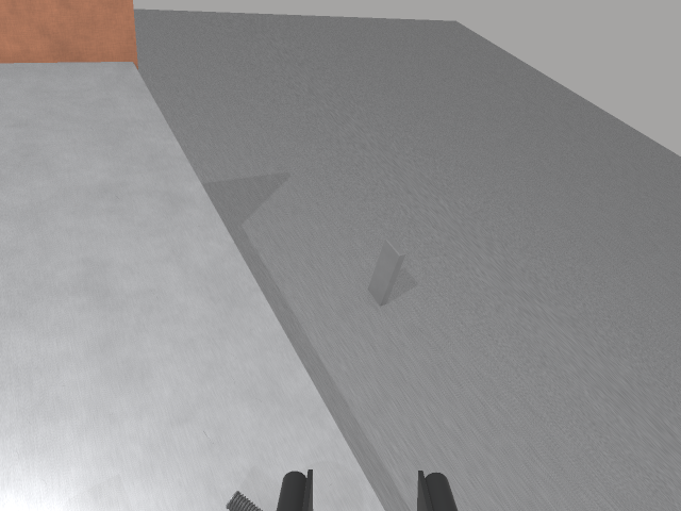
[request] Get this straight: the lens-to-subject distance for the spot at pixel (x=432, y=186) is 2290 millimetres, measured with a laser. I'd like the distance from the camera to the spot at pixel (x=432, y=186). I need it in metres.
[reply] 2.29 m
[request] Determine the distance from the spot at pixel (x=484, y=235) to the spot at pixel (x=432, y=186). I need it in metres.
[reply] about 0.367 m
